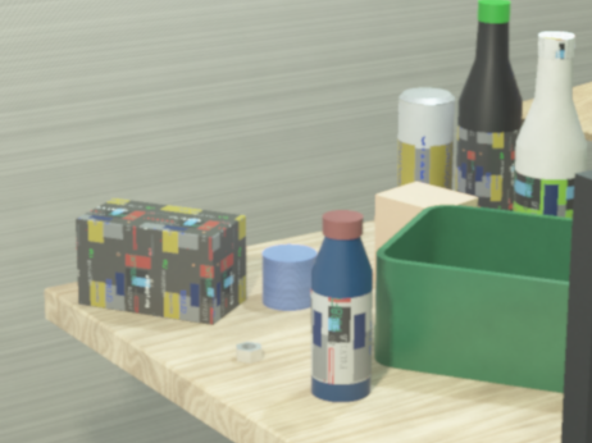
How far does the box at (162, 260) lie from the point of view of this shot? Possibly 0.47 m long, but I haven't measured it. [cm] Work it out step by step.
Physical size ≈ 14.1 cm
Endpoints: (77, 250), (245, 272)
Size in pixels = √((245 - 77)² + (272 - 250)²) = 169 px
Focal length ≈ 1780 px
Depth = focal length × physical size / size in pixels = 1780 × 14.1 / 169 = 148.5 cm
